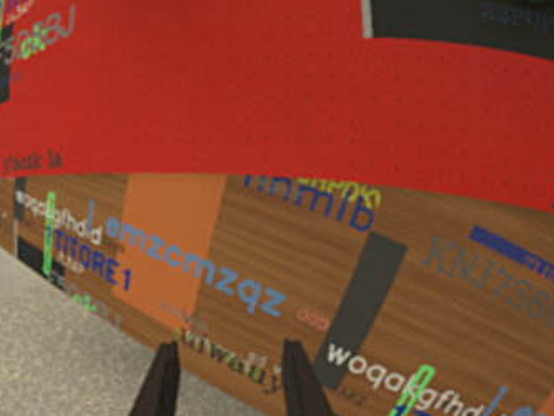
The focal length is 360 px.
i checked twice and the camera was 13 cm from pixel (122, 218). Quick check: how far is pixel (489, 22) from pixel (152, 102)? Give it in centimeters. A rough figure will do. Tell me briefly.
Measured point to point, pixel (489, 22) and pixel (152, 102) are 11 cm apart.
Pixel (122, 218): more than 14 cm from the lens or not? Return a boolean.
False
